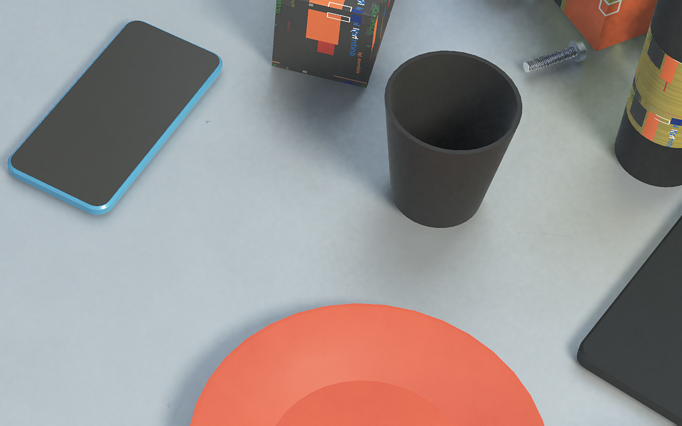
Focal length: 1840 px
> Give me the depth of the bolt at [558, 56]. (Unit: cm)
126.8 cm, roughly.
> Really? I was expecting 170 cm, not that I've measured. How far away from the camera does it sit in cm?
The camera is 126.8 cm from the bolt at [558, 56].
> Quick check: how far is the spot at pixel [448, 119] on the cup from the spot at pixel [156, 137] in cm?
I get 19 cm.
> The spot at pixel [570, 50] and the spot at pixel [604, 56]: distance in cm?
Approximately 2.9 cm.
